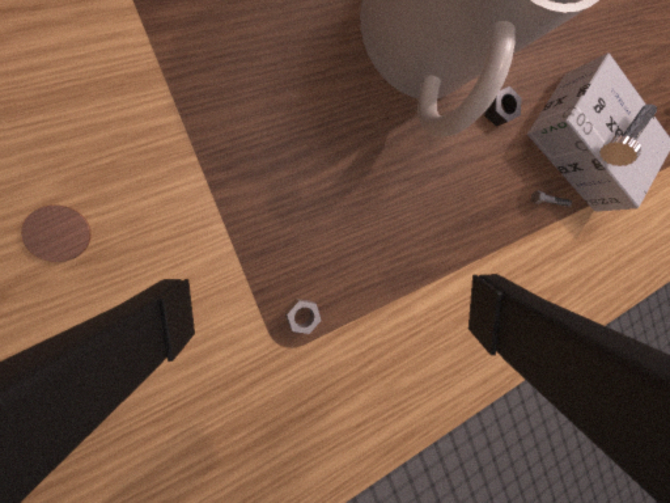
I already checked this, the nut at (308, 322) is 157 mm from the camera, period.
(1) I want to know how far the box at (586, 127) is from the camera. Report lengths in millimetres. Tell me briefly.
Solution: It's 178 mm away.
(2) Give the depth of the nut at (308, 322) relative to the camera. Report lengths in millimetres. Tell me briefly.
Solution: The camera is 157 mm from the nut at (308, 322).
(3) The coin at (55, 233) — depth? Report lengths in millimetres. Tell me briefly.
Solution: 127 mm.
